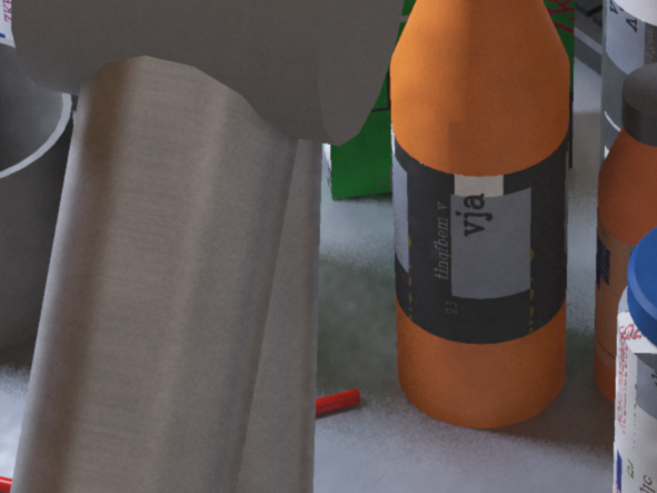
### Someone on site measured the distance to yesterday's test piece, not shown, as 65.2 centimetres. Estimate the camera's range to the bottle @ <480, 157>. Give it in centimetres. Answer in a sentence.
That's 128.8 centimetres.

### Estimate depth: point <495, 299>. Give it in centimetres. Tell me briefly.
132.9 centimetres from the camera.

